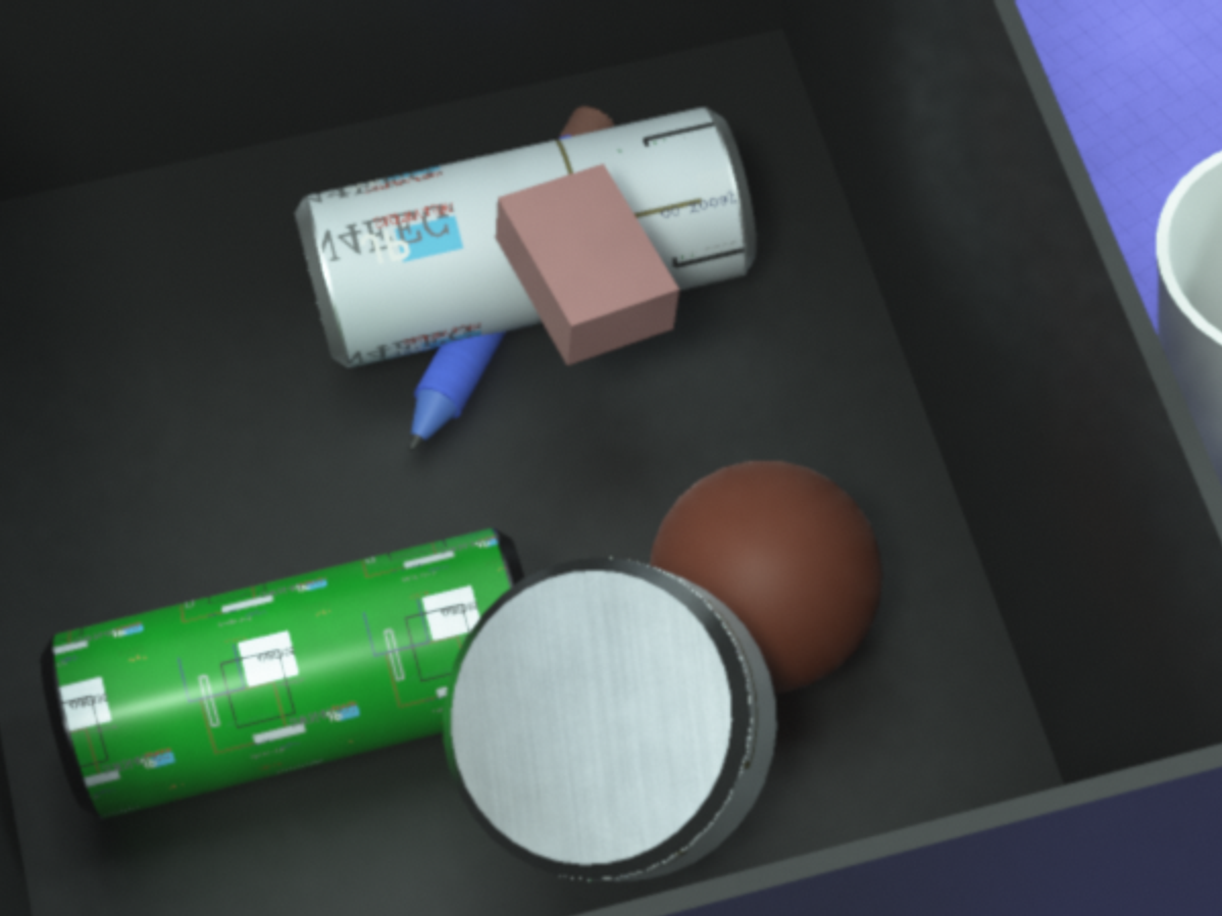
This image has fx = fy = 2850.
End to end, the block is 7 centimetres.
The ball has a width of 8 centimetres.
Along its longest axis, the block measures 7 centimetres.
